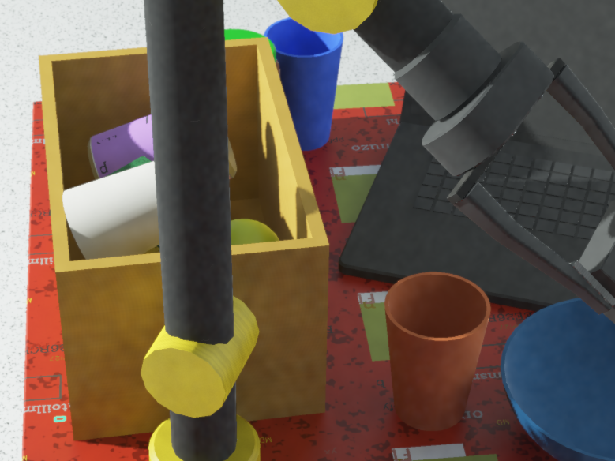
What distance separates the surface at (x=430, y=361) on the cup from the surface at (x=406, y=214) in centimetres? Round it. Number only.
29
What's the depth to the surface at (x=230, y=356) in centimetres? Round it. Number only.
113
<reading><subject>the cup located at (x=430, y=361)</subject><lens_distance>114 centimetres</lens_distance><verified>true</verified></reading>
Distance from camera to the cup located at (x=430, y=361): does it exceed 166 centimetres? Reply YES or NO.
NO
